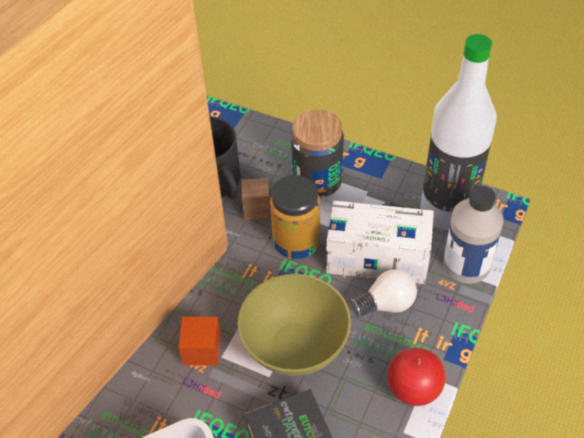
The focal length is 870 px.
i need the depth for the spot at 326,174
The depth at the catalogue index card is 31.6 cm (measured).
around 118.8 cm
